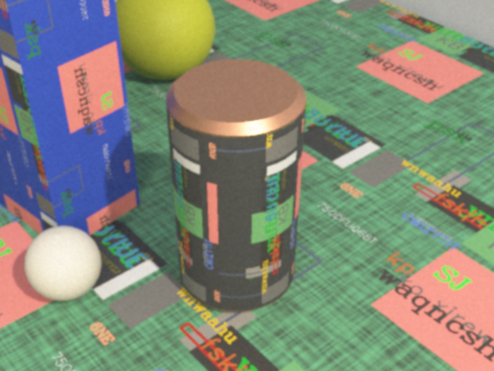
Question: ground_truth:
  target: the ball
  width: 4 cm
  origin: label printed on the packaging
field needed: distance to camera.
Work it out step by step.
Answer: Real size = 4.0 cm (from the question)
Opposite edges: (36, 290), (89, 236)
Apparent size = √((89 − 36)² + (290 − 236)²) = 76 px
Focal length ≈ 700 px
Distance = focal length × real size ÷ apparent size = 700 × 4.0 ÷ 76 = 36.8 cm
